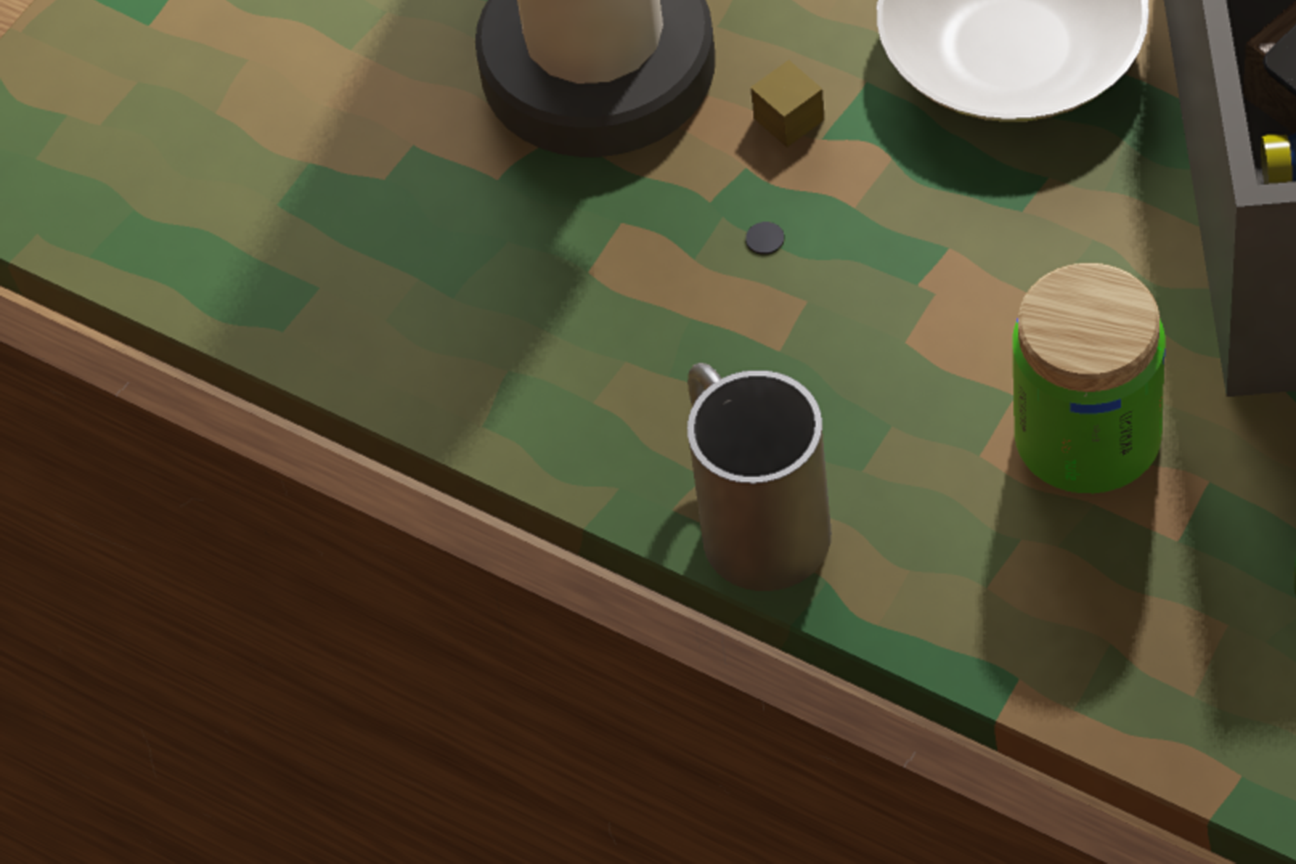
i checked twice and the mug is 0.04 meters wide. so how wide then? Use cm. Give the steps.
Actual span ≈ 4.0 cm (given)
Answer: 4.0 cm
